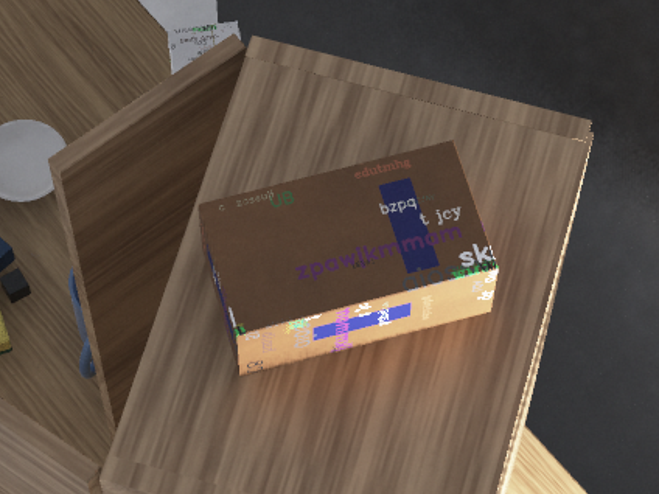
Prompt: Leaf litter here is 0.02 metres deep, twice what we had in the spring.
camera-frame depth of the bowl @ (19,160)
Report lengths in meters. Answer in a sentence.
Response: The z-distance from the camera to the bowl @ (19,160) is 2.15 metres.

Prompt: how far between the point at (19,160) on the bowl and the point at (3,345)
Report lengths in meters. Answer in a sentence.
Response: Measured in 3D, the distance from the point at (19,160) on the bowl to the point at (3,345) is 0.19 metres.

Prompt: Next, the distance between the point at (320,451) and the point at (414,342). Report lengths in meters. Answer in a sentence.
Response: Between the point at (320,451) and the point at (414,342), the distance is 0.09 metres.

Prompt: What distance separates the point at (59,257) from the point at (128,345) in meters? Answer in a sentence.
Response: The straight-line distance between the point at (59,257) and the point at (128,345) is 0.33 metres.

